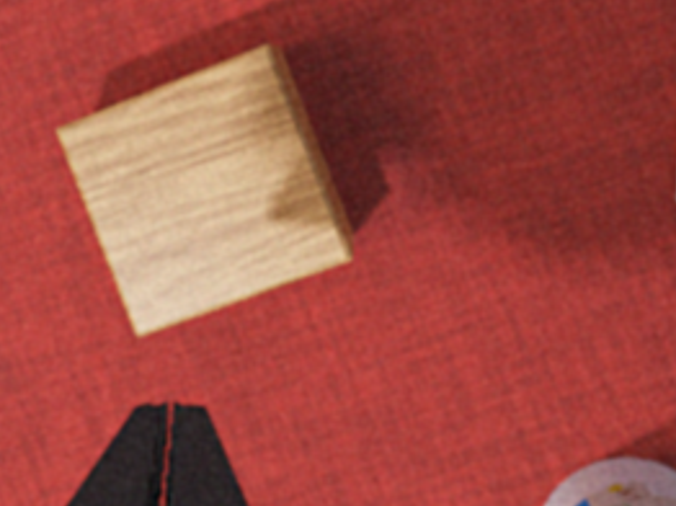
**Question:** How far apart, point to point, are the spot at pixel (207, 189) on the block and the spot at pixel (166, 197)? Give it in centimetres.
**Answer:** As the crow flies, the spot at pixel (207, 189) on the block to the spot at pixel (166, 197) is 1 centimetre.

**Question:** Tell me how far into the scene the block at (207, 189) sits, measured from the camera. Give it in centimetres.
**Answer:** The block at (207, 189) sits 24.2 centimetres from the camera.

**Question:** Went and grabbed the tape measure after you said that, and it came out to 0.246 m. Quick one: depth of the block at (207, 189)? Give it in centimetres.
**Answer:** The depth of the block at (207, 189) is 24.6 centimetres.

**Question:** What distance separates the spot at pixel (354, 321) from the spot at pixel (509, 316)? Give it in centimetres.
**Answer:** As the crow flies, the spot at pixel (354, 321) to the spot at pixel (509, 316) is 3.9 centimetres.

